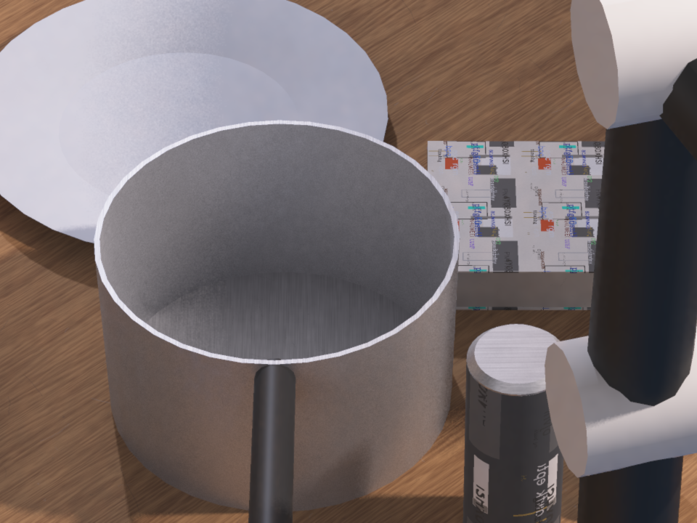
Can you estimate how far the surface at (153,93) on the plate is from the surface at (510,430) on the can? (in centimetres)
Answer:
46 cm
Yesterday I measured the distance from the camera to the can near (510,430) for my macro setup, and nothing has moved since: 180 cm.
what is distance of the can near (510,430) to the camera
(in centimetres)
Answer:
180 cm
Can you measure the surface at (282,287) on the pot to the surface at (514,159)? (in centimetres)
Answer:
16 cm
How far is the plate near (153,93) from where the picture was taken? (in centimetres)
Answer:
215 cm
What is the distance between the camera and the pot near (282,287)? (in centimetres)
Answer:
202 cm
